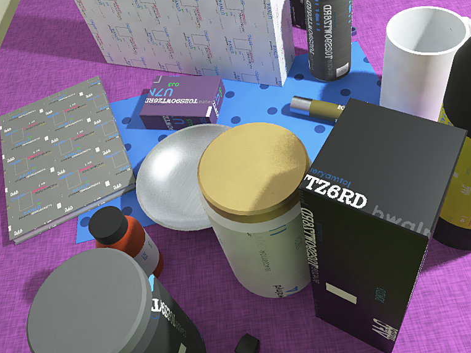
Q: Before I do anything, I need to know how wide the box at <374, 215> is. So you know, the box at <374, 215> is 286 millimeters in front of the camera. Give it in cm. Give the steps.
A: Distance = 28.6 cm (your figure)
Opposite edges: (299, 199), (429, 243)
Span in the image = √((429 - 299)² + (243 - 199)²) = 137 px
Focal length ≈ 440 px
Actual span = distance · span in the image / focal length = 28.6 · 137 / 440 = 8.9 cm
